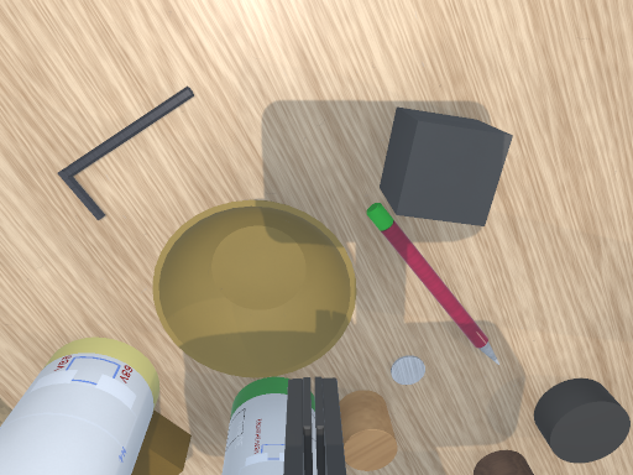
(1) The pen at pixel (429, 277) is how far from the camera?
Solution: About 0.263 meters
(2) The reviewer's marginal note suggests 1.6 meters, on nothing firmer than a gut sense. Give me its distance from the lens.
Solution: About 0.263 meters
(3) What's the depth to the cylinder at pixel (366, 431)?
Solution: About 0.272 meters
